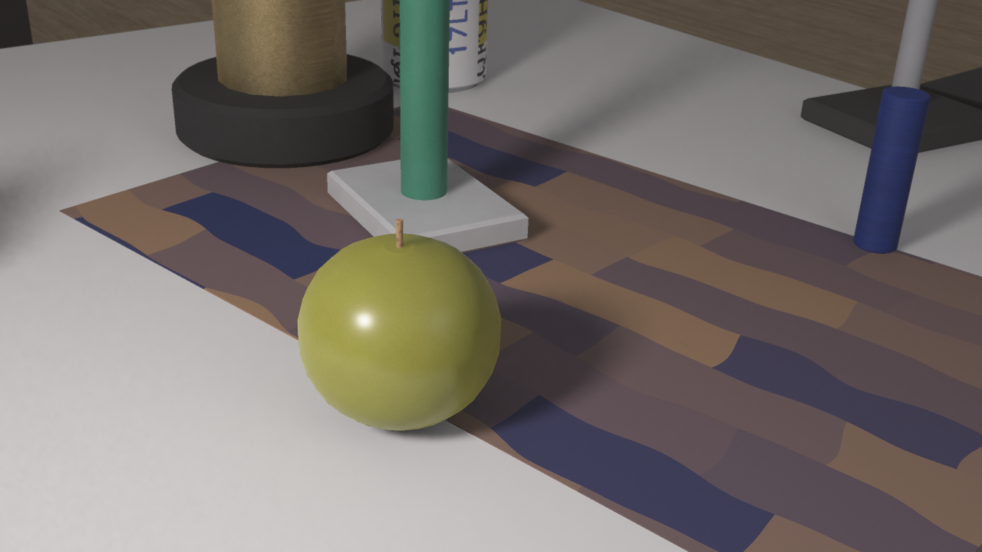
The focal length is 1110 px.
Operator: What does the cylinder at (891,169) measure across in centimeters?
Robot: In reality, the cylinder at (891,169) is 2.1 centimeters wide.
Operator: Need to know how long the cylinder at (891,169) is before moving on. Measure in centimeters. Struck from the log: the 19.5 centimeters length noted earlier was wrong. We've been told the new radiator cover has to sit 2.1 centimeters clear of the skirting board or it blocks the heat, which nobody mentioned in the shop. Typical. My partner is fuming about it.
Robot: The span of the cylinder at (891,169) along its longest direction is 8.2 centimeters.
